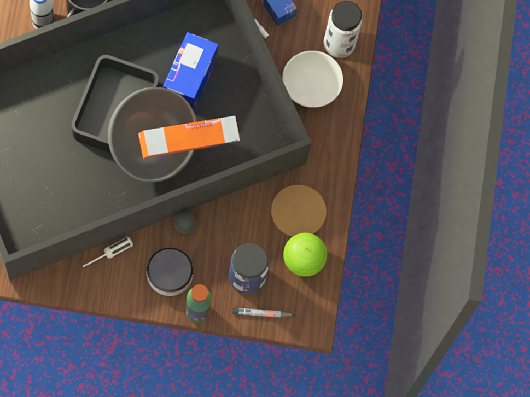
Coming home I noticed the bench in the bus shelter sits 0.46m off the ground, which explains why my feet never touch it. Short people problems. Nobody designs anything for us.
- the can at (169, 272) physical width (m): 0.08
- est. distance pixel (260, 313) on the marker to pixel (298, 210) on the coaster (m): 0.21
